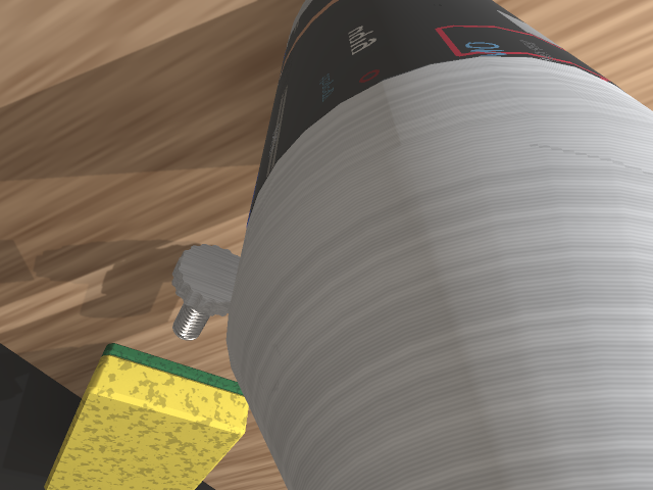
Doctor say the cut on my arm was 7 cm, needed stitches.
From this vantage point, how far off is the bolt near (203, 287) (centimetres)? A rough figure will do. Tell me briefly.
The bolt near (203, 287) sits 16 cm from the camera.
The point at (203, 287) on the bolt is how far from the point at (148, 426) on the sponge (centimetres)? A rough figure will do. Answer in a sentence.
The straight-line distance between the point at (148, 426) on the sponge and the point at (203, 287) on the bolt is 10 cm.
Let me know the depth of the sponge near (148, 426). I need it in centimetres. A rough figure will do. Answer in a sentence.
Seen from the camera, the sponge near (148, 426) lies at a depth of 21 cm.
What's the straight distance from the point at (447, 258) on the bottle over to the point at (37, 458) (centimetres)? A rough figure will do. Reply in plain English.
Straight-line distance, the point at (447, 258) on the bottle to the point at (37, 458): 34 cm.
